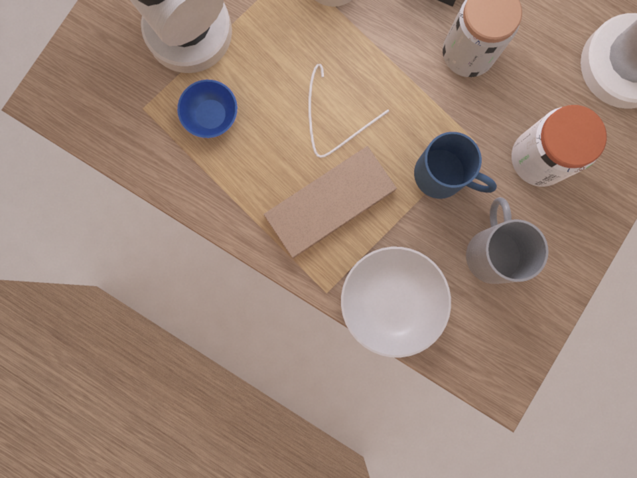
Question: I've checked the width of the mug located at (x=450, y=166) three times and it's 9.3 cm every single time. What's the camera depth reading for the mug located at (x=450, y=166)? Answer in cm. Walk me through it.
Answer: Real size ≈ 9.3 cm, as given
Opposite edges: (414, 169), (481, 160)
Size in pixels = √((481 − 414)² + (169 − 160)²) = 68 px
Focal length ≈ 610 px
Depth = focal length × real size / size in pixels = 610 × 9.3 / 68 = 83.4 cm
